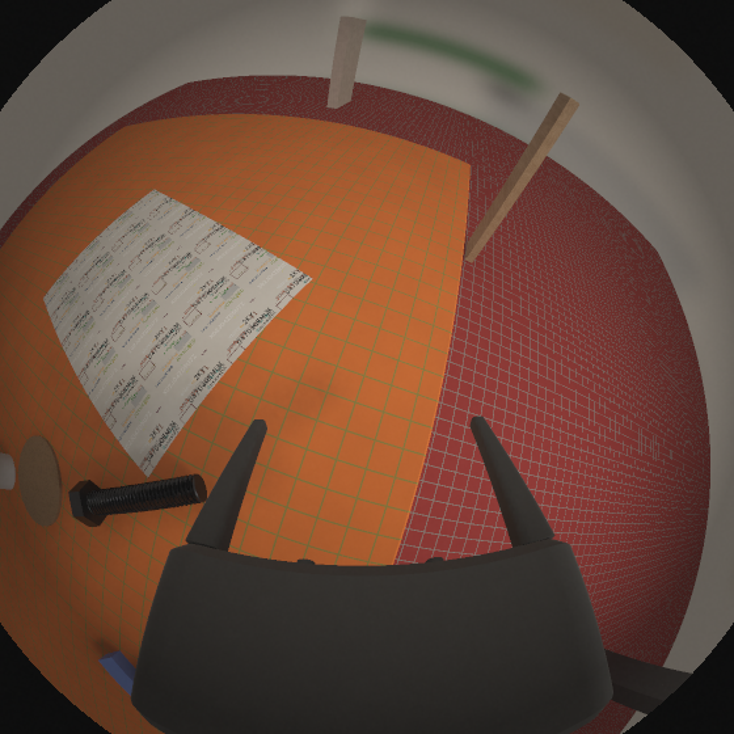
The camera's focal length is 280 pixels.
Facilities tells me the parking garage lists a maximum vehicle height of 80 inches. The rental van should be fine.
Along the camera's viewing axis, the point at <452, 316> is 9.4 inches out.
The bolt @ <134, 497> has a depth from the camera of 4.8 inches.
